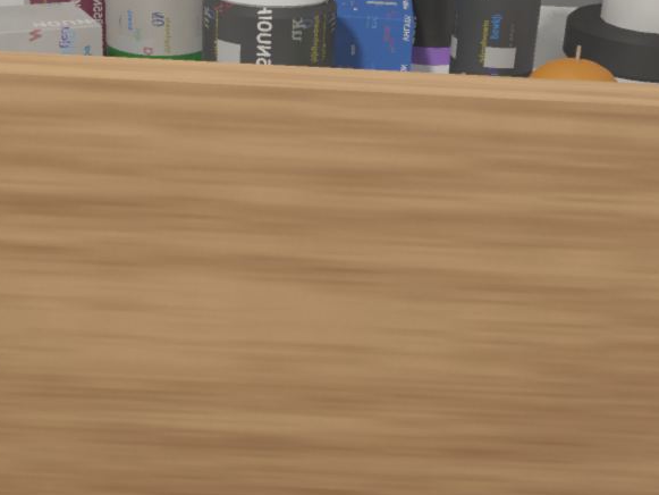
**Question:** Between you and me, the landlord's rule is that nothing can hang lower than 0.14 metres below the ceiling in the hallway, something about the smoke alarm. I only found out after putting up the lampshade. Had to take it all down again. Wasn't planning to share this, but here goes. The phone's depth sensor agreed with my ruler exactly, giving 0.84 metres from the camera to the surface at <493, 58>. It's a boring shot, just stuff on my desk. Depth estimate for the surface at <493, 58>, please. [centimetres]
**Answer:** The distance from the camera to the surface at <493, 58> is 84 cm.

